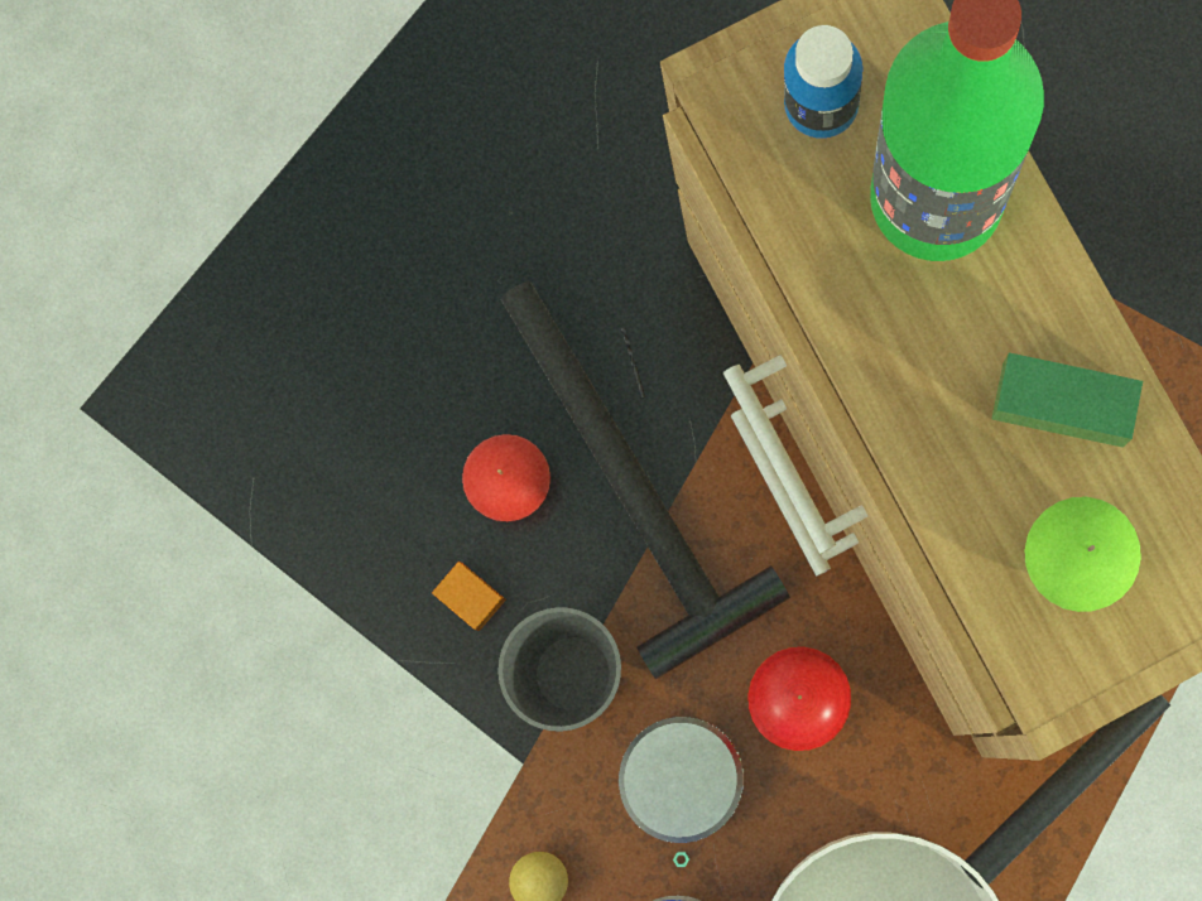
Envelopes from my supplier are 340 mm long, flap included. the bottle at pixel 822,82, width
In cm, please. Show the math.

Distance from the camera ≈ 114.3 cm
Endpoints: (784, 82), (861, 82)
Span in the image = 861 − 784 = 77 px
Focal length ≈ 2130 px
Real span = distance from the camera × span in the image / focal length = 114.3 × 77 / 2130 = 4.1 cm
